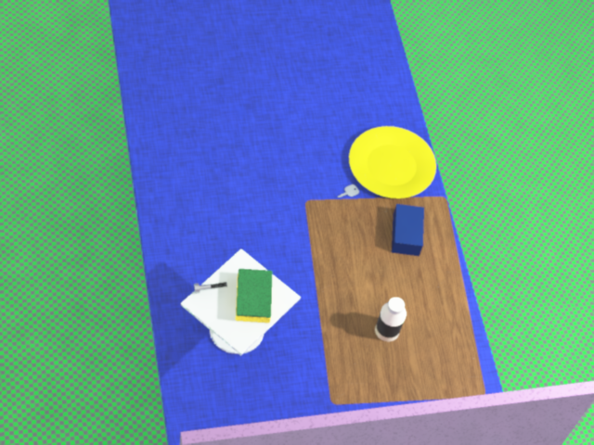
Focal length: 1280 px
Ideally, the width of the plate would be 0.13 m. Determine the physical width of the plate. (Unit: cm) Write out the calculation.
Distance from the camera ≈ 269.2 cm
Edge pixels: (351, 148), (433, 176)
Size in pixels = √((433 - 351)² + (176 - 148)²) = 87 px
Actual size = distance from the camera · size in pixels / focal length = 269.2 · 87 / 1280 = 18.3 cm
